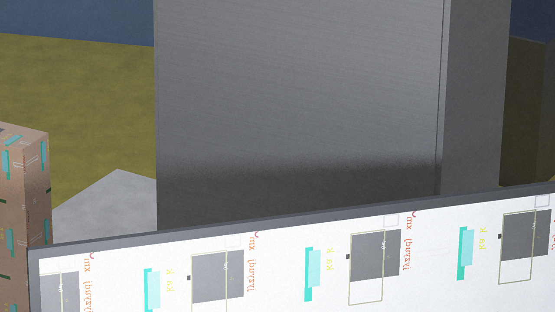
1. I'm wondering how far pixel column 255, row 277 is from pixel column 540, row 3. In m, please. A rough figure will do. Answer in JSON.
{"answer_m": 3.3}
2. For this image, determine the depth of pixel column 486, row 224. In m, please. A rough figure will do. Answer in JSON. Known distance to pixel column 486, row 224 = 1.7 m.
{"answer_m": 1.7}
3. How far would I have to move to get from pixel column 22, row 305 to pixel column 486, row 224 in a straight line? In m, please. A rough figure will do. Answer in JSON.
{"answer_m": 0.7}
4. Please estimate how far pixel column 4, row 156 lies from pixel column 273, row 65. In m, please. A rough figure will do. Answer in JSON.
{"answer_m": 0.3}
